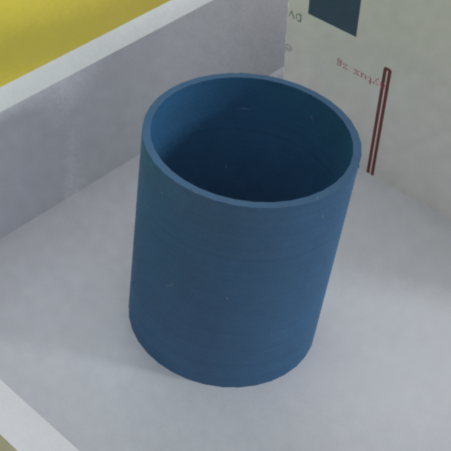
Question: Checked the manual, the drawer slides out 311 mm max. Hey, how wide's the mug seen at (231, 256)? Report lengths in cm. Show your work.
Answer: Depth ~ 39.1 cm
Endpoints: (136, 203), (335, 255)
Span in the image = sqrt((335 - 136)**2 + (255 - 203)**2) = 206 px
Focal length ~ 1030 px
Actual span = depth * span in the image / focal length = 39.1 * 206 / 1030 = 7.8 cm
